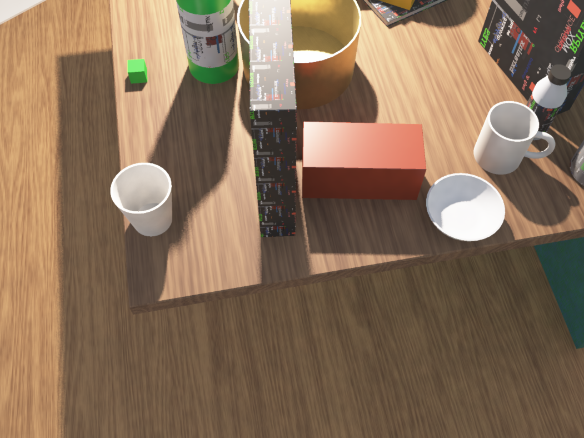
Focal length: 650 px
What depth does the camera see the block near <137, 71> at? The depth is 1.106 m.
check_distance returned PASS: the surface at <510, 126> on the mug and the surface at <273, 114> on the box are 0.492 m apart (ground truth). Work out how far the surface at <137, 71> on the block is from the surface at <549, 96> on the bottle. It comes to 0.675 m.
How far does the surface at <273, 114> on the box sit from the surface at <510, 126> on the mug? The answer is 0.492 m.
